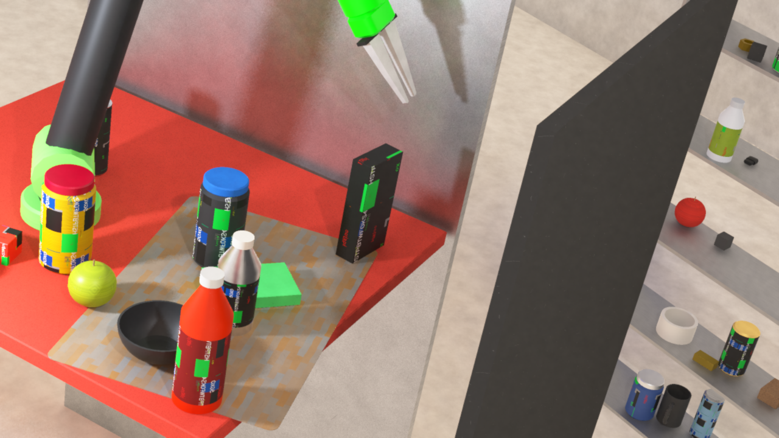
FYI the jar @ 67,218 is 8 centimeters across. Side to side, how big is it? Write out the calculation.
Physical span = 8.0 cm (given)
There's nothing to calculate: the width is 8.0 cm.
